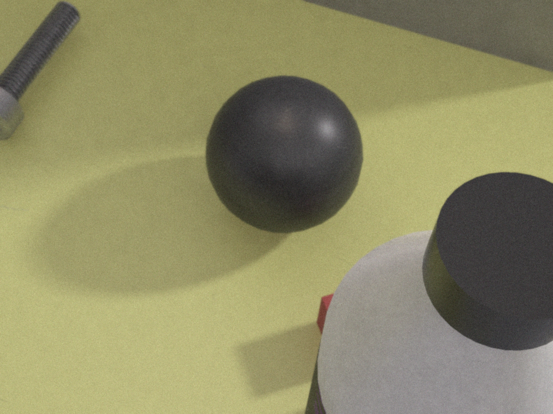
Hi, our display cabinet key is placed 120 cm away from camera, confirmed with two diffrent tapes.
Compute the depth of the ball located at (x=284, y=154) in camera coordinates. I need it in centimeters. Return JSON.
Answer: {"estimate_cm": 28.6}
